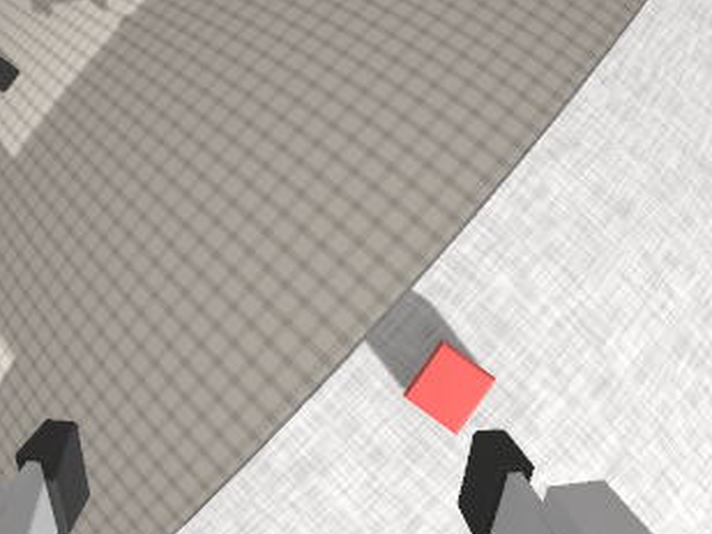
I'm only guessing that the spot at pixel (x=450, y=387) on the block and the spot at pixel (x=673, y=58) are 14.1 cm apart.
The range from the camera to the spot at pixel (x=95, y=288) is 95.6 cm.
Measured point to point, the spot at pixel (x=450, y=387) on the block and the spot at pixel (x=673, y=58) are 20.2 cm apart.
